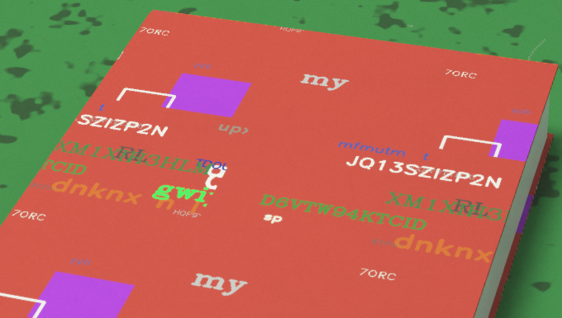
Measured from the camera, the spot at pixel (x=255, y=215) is 444 mm away.
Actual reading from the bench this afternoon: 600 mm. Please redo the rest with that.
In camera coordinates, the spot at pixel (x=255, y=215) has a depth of 600 mm.
